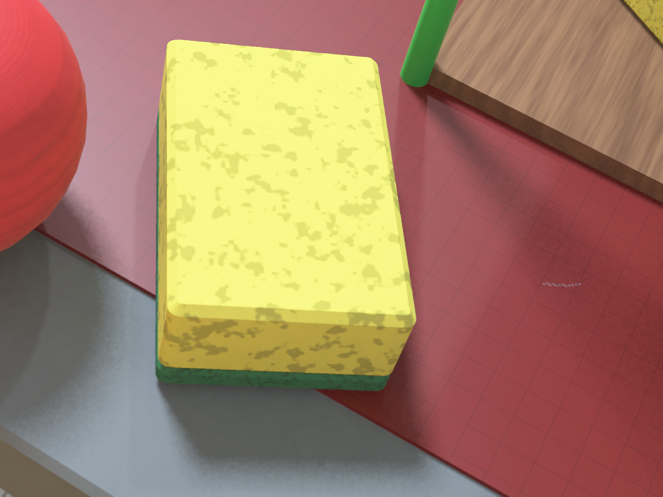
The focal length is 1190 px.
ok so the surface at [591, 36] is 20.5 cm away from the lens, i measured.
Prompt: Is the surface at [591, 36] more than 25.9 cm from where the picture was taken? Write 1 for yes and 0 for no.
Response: 0

